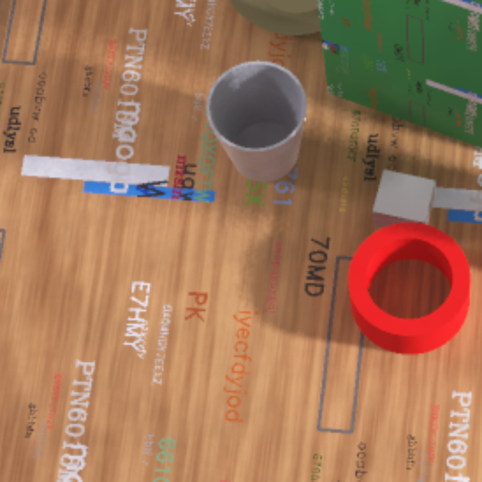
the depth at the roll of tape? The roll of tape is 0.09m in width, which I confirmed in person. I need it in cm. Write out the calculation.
Real size ≈ 9.0 cm, as given
Edge pixels: (349, 288), (468, 288)
Size in pixels = 468 − 349 = 119 px
Focal length ≈ 2080 px
Depth = focal length × real size / size in pixels = 2080 × 9.0 / 119 = 157.3 cm
